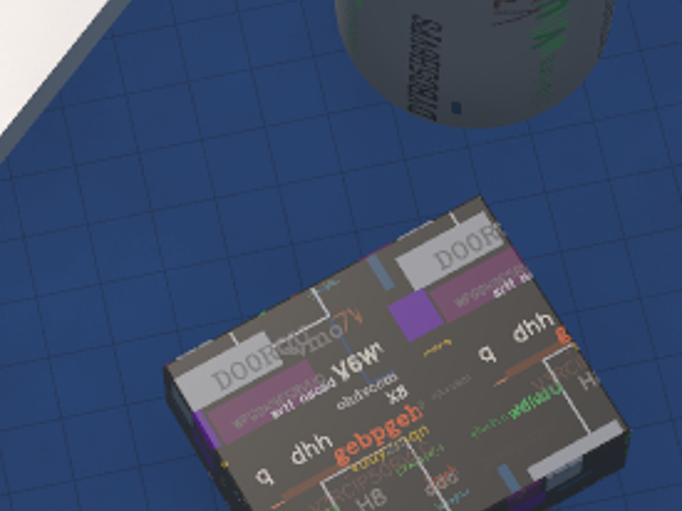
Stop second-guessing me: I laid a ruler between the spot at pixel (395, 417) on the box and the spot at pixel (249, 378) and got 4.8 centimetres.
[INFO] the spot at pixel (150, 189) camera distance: 140 centimetres.
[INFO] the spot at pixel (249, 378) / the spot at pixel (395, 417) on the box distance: 4.8 centimetres.
